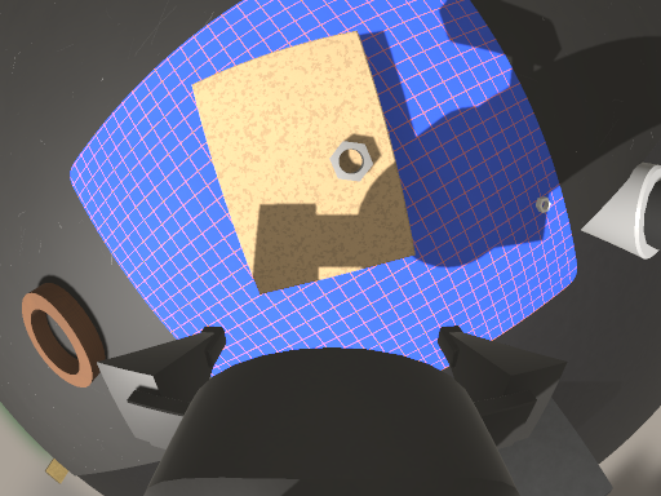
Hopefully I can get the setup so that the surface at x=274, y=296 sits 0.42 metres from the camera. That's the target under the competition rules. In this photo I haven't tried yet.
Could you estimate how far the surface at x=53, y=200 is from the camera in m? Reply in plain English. 0.16 metres or so.
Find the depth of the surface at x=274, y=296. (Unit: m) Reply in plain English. 0.18 metres.
